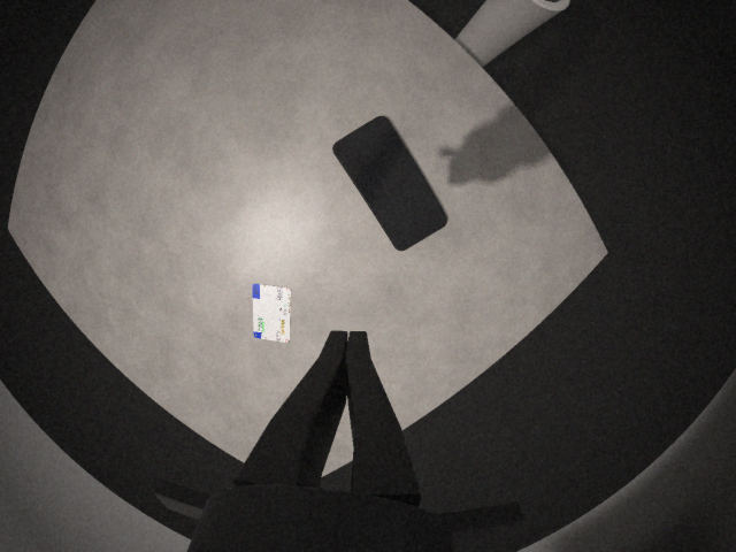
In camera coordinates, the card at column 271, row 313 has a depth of 404 millimeters.
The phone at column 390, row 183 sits 338 millimeters from the camera.
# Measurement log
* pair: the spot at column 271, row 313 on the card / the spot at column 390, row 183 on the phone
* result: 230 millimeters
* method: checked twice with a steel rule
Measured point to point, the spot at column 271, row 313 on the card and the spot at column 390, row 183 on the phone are 230 millimeters apart.
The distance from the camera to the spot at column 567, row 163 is 984 millimeters.
